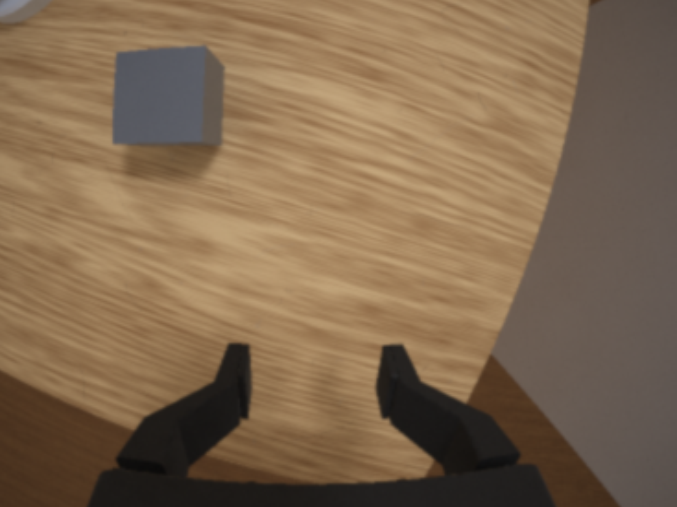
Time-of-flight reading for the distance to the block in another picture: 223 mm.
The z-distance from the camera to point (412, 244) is 242 mm.
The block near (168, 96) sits 170 mm from the camera.
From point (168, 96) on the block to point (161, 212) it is 79 mm.
